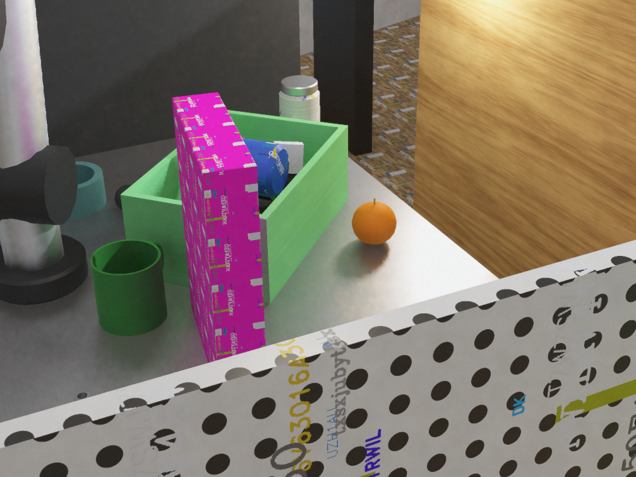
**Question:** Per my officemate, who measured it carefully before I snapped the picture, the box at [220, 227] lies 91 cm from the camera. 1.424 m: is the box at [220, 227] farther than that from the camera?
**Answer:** No.

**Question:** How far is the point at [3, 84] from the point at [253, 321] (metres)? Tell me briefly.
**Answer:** 0.416 m

